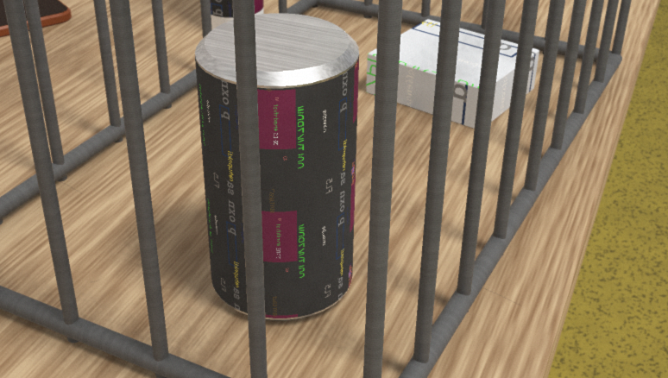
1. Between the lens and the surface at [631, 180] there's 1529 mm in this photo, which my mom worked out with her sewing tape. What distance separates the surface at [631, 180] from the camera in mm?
1529 mm.
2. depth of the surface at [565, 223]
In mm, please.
358 mm.
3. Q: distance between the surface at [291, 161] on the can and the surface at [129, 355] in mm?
79 mm.
